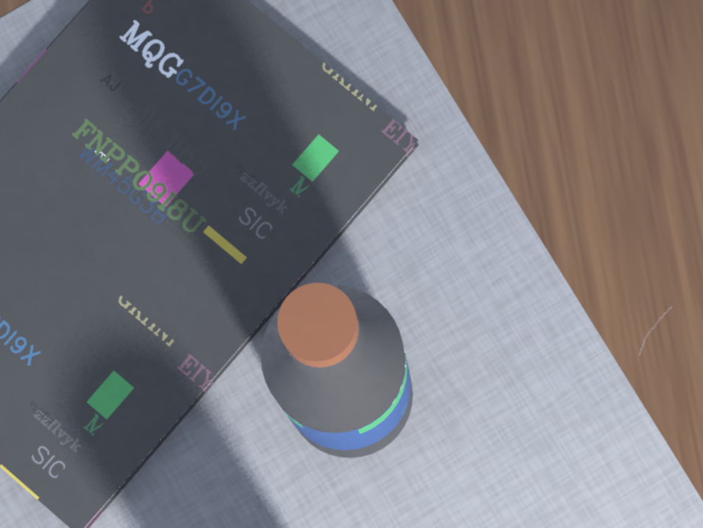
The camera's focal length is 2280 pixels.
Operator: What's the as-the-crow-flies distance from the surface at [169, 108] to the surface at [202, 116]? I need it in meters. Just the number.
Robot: 0.017
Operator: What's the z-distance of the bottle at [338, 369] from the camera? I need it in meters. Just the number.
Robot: 0.891
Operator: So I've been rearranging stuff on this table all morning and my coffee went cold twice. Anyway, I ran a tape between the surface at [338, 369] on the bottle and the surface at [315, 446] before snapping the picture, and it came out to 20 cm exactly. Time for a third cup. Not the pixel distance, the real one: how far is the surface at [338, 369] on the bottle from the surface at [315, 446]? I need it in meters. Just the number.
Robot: 0.2
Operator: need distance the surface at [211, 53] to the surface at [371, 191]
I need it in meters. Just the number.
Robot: 0.107
